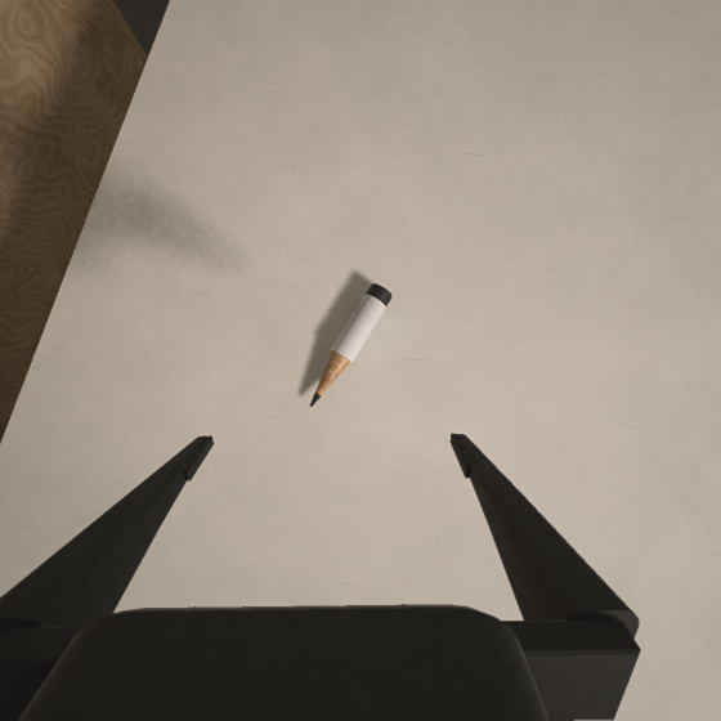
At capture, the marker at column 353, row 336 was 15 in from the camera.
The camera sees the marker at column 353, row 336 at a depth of 15 in.
